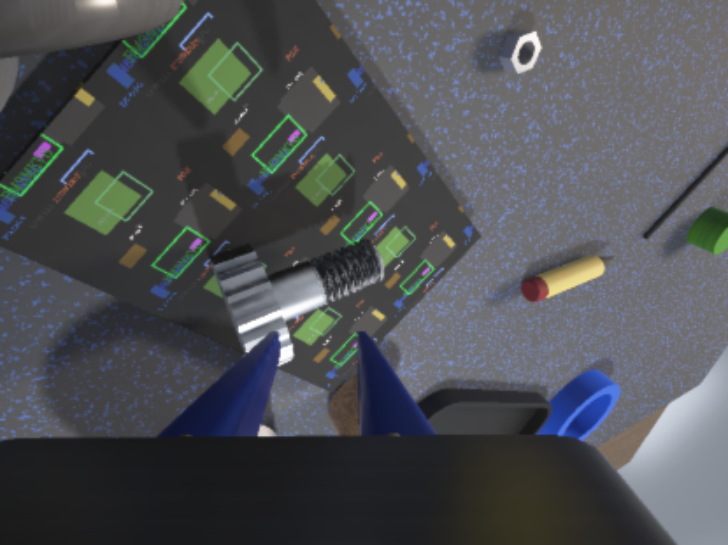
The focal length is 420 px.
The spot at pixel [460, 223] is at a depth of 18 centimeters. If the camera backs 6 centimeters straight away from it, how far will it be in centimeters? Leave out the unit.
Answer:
24
